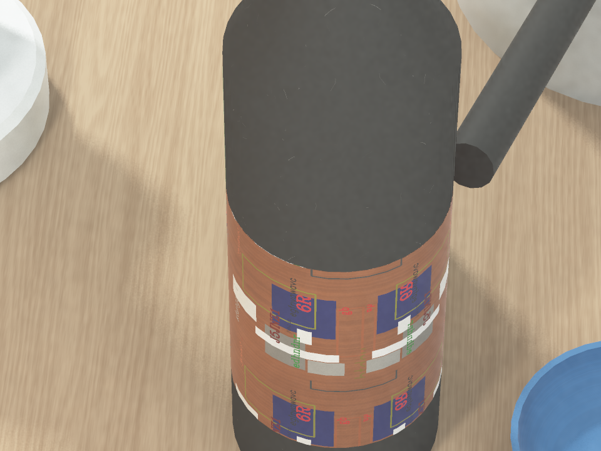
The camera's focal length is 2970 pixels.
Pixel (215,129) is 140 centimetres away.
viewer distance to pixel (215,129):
140 centimetres
